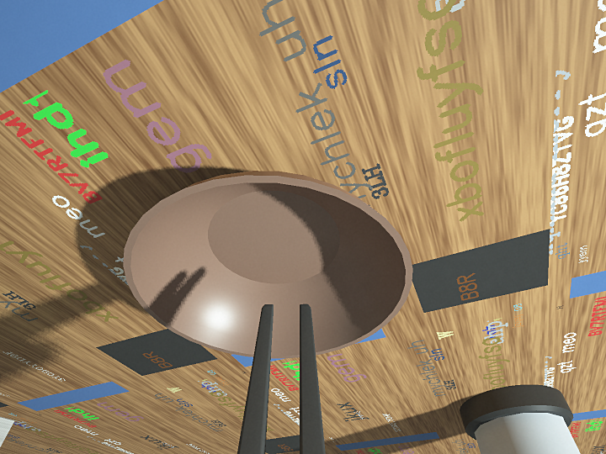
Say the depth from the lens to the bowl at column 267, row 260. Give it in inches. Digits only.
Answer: 7.8
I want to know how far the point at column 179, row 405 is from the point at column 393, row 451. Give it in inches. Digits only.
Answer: 10.3
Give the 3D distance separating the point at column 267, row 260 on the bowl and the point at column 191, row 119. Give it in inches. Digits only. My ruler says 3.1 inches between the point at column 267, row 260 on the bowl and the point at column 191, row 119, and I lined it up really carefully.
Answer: 3.1
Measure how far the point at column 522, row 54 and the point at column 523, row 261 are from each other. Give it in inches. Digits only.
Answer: 4.4
